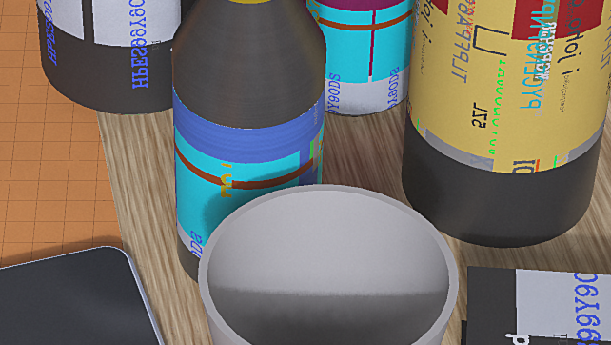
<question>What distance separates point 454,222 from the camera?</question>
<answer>Around 776 mm.</answer>
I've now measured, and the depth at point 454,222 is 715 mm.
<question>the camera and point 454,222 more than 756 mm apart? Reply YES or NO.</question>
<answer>NO</answer>
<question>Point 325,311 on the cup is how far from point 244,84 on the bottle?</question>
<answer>Straight line: 83 mm.</answer>
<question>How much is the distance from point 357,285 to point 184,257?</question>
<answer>78 mm</answer>
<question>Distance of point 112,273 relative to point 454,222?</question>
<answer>Straight line: 123 mm.</answer>
